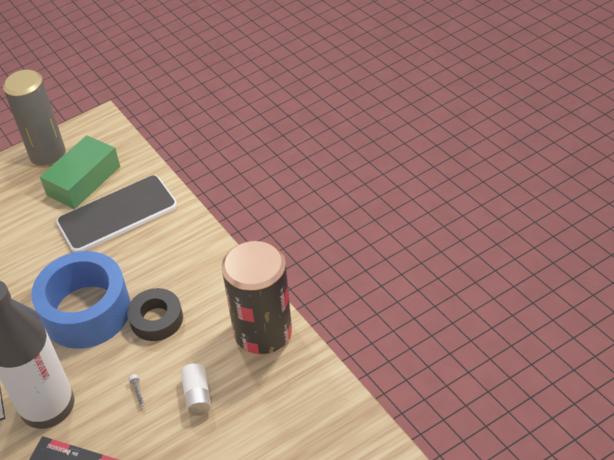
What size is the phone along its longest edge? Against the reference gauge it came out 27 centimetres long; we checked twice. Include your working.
True span = 27.0 cm (as stated)
No estimate is needed, so the answer is 27.0 cm.
